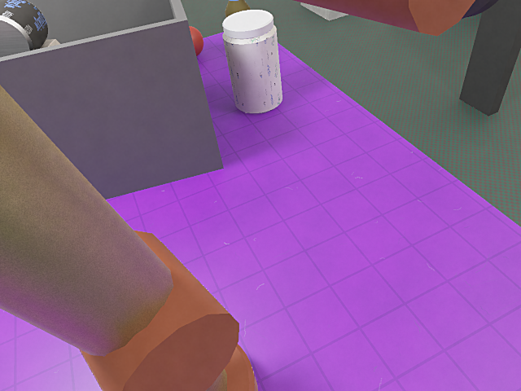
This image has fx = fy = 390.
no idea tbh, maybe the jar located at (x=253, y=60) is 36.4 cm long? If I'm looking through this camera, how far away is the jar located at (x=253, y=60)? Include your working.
True size ≈ 16.3 cm
Endpoints: (245, 10), (264, 113)
Apparent size = √((264 − 245)² + (113 − 10)²) = 105 px
Depth = focal length × true size / apparent size = 390 × 16.3 / 105 = 60.5 cm
